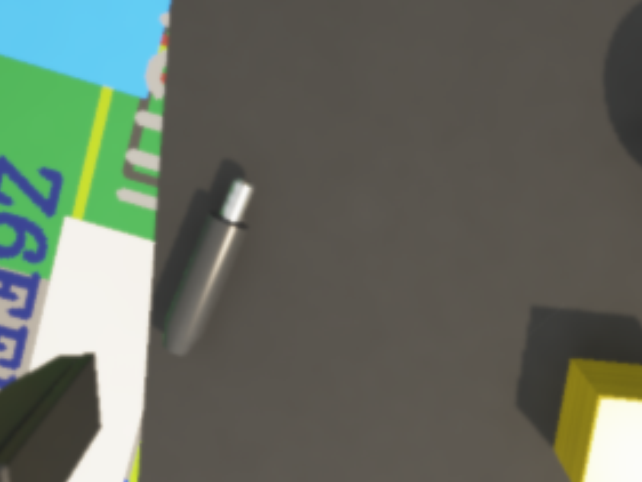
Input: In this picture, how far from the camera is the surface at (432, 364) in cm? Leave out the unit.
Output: 23.9
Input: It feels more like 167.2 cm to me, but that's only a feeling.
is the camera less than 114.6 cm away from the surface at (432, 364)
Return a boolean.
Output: true
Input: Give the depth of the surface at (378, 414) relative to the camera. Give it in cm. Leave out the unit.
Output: 24.2
